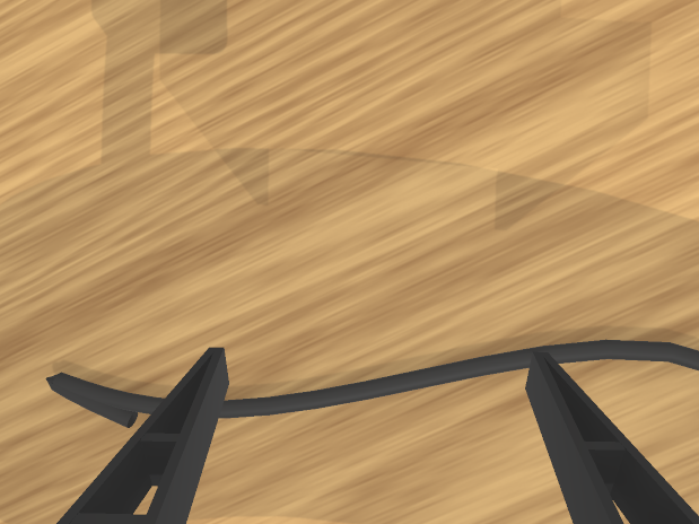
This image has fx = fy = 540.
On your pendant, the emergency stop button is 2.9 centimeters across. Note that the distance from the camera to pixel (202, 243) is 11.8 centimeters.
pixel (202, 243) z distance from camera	11.8 centimeters
